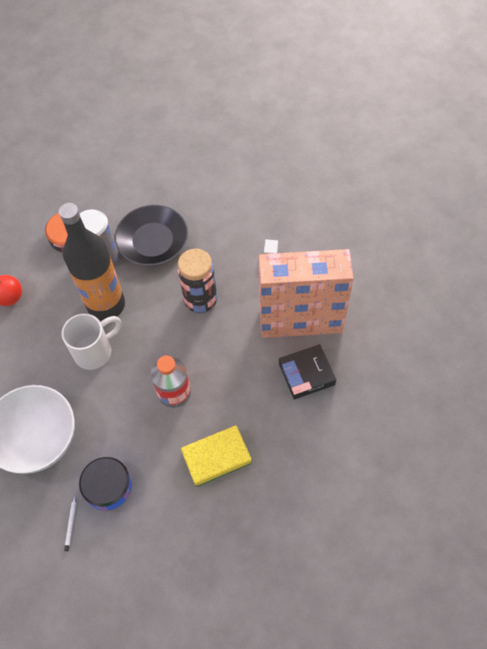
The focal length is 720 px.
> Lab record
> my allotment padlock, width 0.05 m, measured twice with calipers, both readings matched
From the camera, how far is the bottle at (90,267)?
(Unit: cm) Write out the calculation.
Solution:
Actual size ~ 7.2 cm
Edge pixels: (69, 269), (108, 252)
Size in pixels = sqrt((108 - 69)**2 + (269 - 252)**2) = 43 px
Depth = focal length * actual size / size in pixels = 720 * 7.2 / 43 = 120.6 cm
